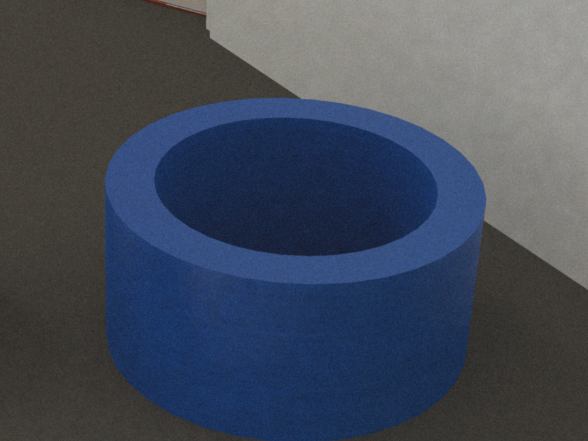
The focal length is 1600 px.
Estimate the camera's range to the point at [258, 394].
The camera is 403 mm from the point at [258, 394].
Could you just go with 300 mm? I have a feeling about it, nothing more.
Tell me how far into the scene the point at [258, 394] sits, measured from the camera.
403 mm or so.
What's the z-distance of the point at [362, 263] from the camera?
About 395 mm.
